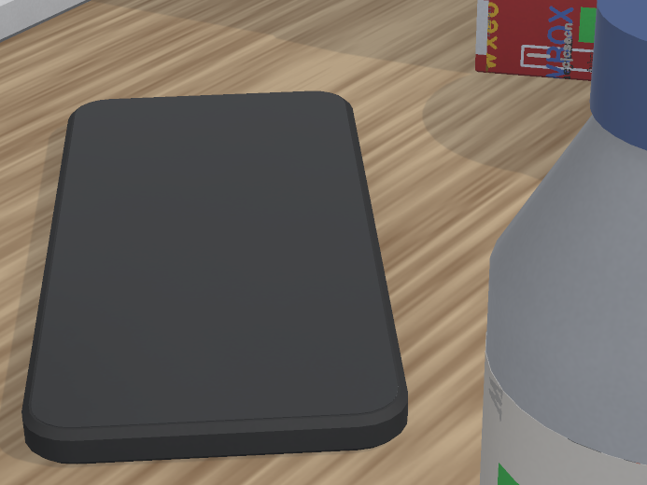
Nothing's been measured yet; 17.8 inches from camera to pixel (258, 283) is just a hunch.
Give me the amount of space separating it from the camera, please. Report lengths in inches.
about 14 inches

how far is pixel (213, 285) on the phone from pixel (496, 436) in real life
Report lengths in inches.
about 5.8 inches

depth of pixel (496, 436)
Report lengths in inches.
about 8.4 inches

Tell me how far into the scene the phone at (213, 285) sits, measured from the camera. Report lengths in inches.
about 14 inches

